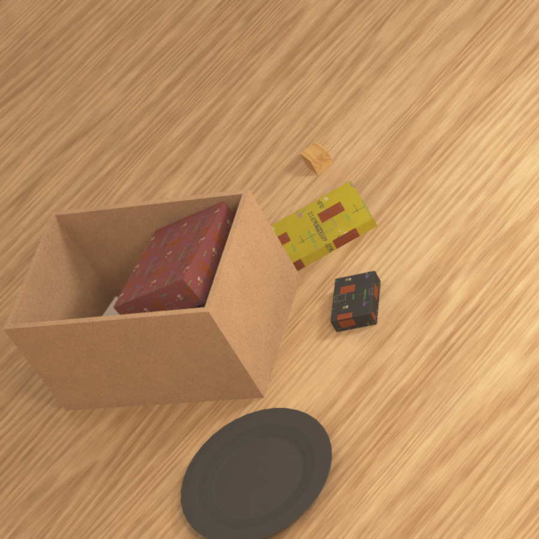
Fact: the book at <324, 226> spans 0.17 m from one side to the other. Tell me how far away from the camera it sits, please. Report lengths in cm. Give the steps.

Actual span ≈ 17.0 cm (given)
Endpoints: (284, 248), (364, 203)
Span in the image = √((364 - 284)² + (248 - 203)²) = 92 px
Focal length ≈ 1900 px
Depth = focal length × actual span / span in the image = 1900 × 17.0 / 92 = 351.1 cm
